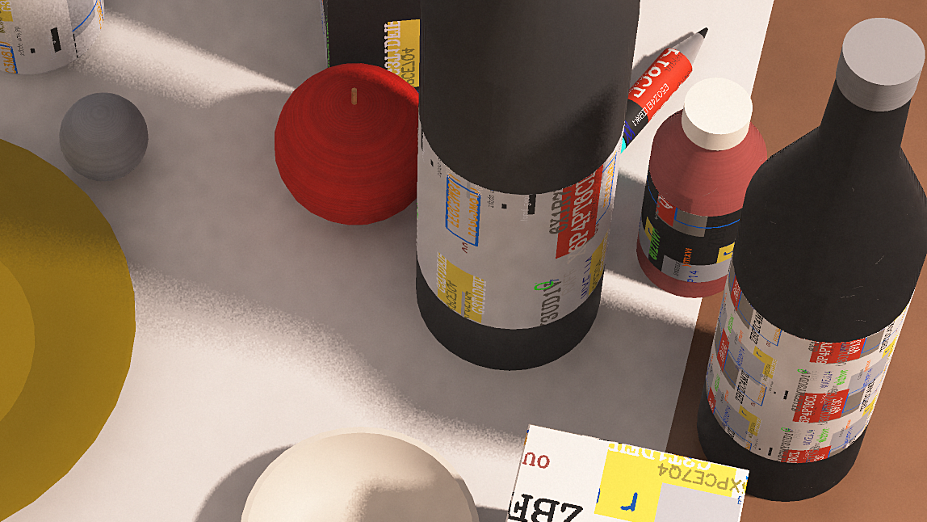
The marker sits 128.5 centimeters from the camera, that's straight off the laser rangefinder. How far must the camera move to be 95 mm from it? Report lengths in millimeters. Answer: 1190 mm.
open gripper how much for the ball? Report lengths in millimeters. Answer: 42 mm.
